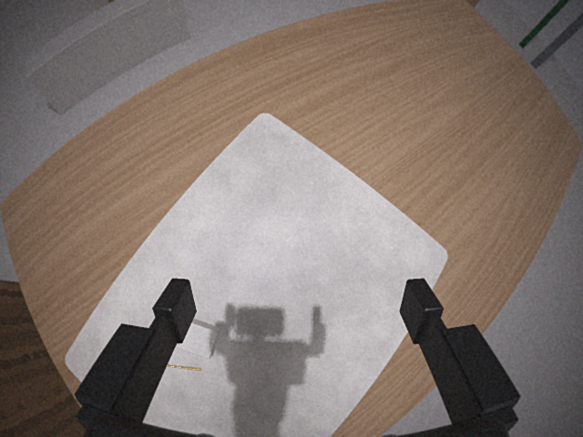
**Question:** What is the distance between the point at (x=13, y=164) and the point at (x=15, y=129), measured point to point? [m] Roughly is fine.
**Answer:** ~0.26 meters.

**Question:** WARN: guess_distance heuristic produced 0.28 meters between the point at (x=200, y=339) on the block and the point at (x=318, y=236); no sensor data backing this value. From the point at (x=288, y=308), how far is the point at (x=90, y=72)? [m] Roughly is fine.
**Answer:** ~1.55 meters.

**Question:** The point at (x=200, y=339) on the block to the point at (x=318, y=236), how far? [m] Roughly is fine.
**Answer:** ~0.19 meters.

